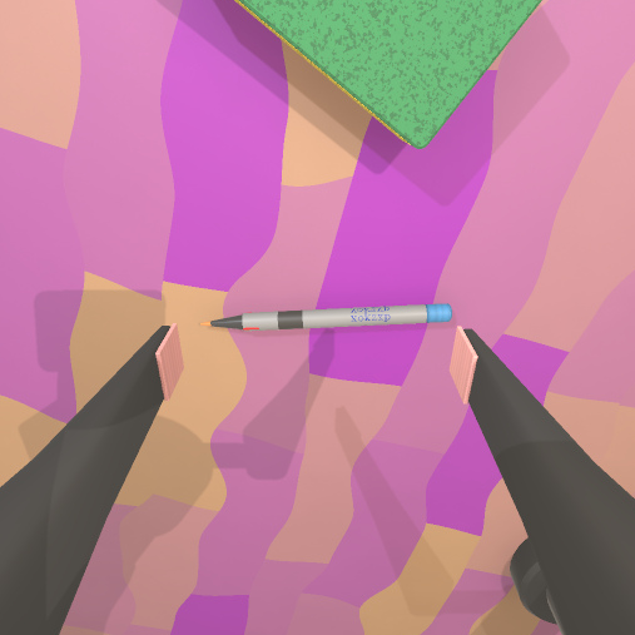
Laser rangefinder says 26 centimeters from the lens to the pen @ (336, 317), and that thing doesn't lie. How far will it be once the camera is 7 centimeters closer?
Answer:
19 centimeters
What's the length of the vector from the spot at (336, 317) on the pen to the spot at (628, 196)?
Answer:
17 centimeters
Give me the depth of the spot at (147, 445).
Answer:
31.8 centimeters
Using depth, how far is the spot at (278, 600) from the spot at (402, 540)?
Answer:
12.9 centimeters
